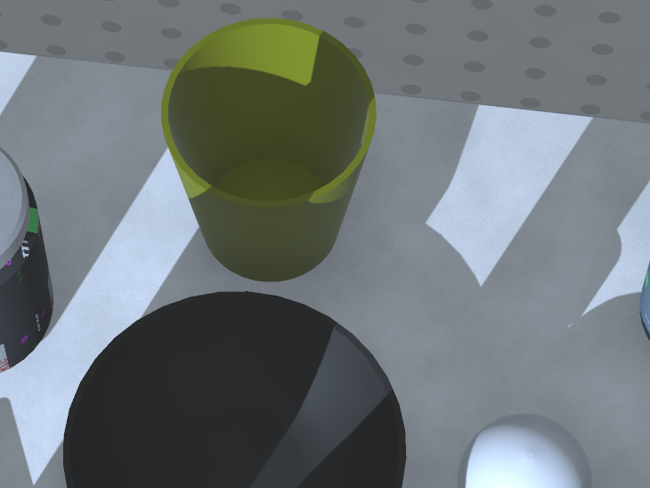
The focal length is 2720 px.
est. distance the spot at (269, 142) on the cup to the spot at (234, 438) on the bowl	5.5 inches
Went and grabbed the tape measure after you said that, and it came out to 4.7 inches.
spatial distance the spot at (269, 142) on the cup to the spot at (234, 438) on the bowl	4.7 inches
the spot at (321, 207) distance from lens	38.2 inches
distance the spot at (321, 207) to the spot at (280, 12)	12.6 inches
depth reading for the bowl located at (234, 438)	39.6 inches
